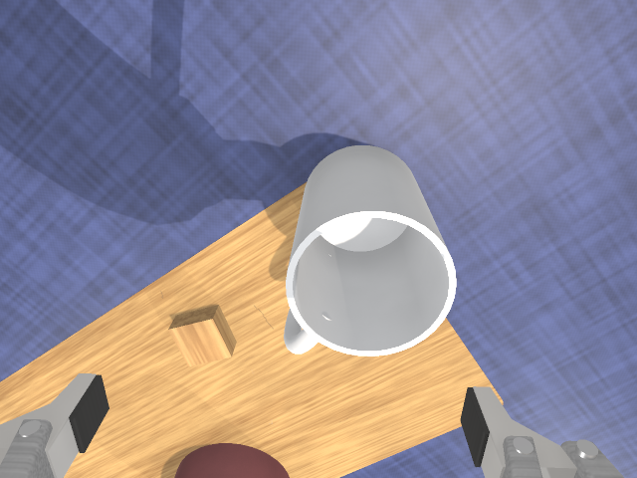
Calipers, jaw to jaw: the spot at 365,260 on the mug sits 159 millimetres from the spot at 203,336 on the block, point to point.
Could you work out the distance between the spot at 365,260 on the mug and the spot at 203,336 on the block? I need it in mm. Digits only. 159
